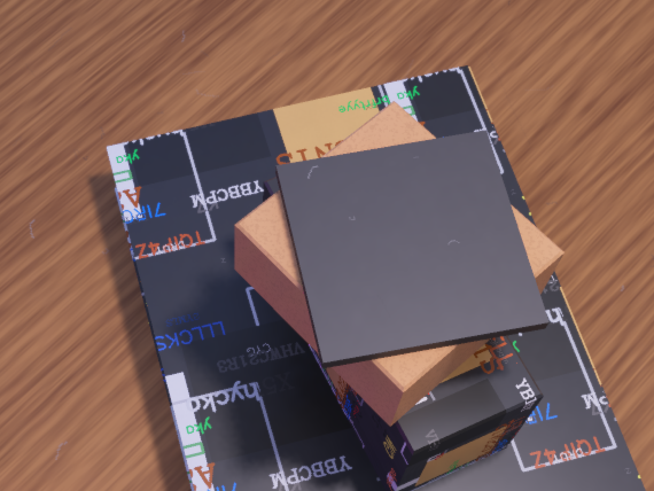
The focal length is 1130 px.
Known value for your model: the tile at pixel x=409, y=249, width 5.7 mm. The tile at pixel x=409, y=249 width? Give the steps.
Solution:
5.7 mm can't be right, so I'll go by the picture.
Distance from the camera ~ 28.7 cm
Edges: (298, 267), (517, 227)
Size in the image = sqrt((517 - 298)**2 + (267 - 227)**2) = 223 px
True size = distance from the camera * size in the image / focal length = 28.7 * 223 / 1130 = 5.7 cm
